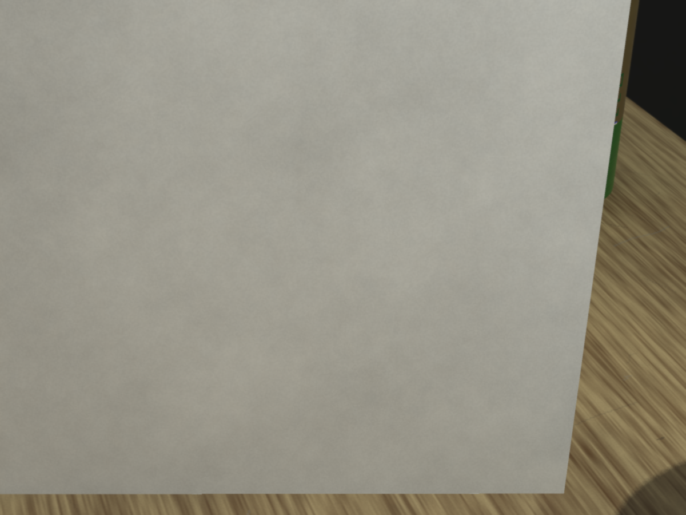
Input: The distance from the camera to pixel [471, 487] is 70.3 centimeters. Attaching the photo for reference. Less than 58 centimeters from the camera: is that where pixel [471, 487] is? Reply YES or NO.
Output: NO
